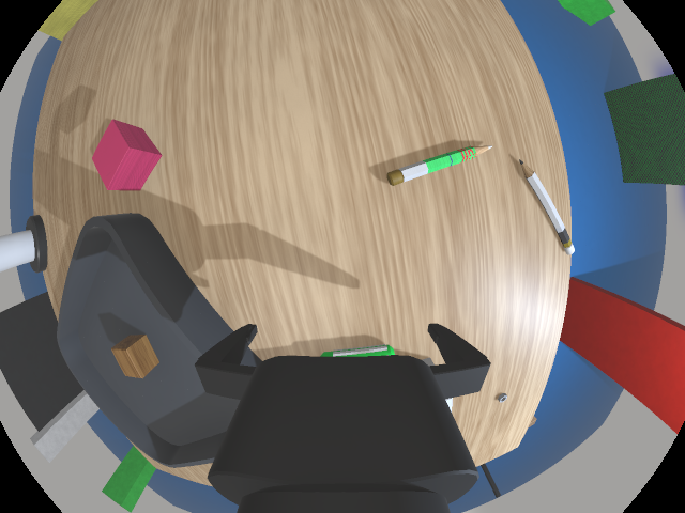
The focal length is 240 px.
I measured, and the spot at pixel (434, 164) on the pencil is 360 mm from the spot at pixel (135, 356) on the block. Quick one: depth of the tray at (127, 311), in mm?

approximately 201 mm

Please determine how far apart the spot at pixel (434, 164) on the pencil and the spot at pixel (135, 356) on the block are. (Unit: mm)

360 mm

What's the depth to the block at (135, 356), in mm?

approximately 177 mm

